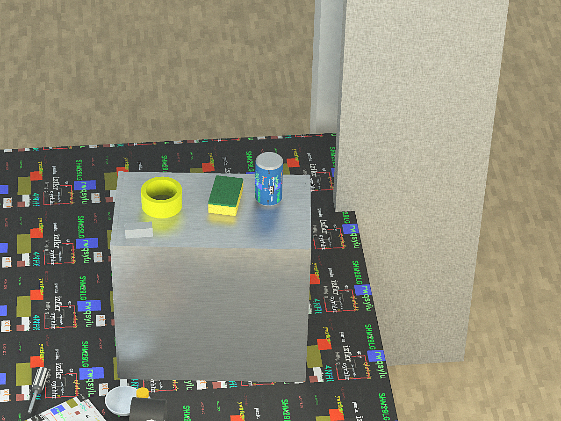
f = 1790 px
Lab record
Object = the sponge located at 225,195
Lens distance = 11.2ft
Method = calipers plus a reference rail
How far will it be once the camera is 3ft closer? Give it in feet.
8.2ft

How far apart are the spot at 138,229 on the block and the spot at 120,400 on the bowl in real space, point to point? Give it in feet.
1.3ft

